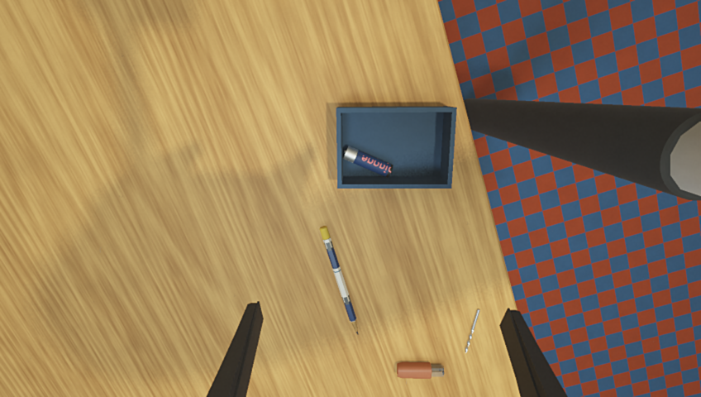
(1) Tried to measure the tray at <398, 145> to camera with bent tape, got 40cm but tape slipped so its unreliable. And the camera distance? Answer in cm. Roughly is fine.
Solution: 39cm
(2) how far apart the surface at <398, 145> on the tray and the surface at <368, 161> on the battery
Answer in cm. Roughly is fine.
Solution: 4cm
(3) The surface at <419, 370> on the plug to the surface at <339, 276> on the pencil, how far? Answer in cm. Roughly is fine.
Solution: 15cm
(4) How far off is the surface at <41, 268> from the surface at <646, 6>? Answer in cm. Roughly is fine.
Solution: 149cm
